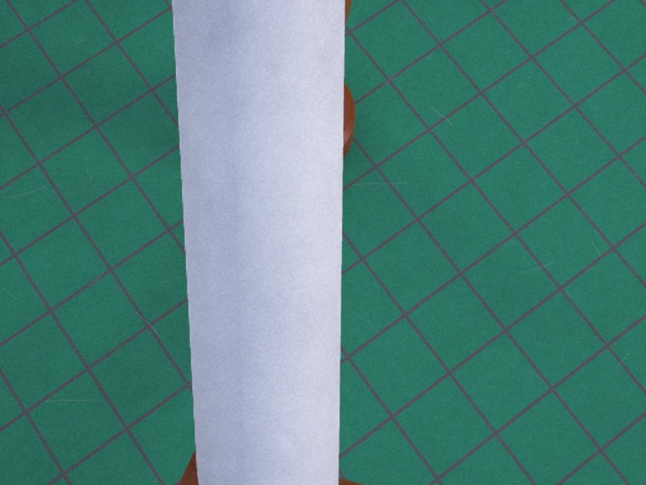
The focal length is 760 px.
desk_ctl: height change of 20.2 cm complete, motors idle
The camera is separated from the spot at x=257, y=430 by 21.9 cm.
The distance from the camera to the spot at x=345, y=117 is 49.6 cm.
